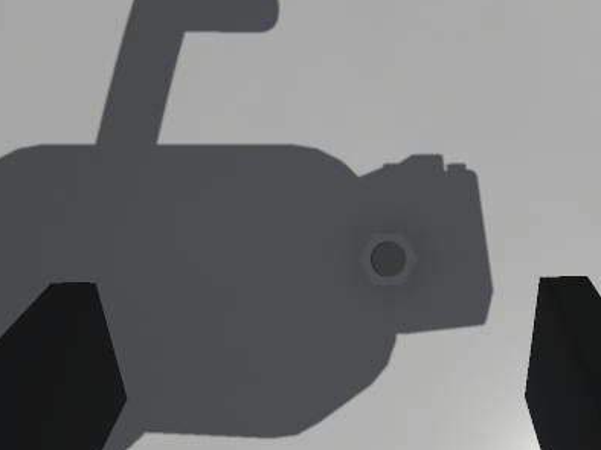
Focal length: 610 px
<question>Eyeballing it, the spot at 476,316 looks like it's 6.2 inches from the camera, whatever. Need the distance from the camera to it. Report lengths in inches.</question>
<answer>5.9</answer>
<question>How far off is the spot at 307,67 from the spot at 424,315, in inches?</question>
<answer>2.8</answer>
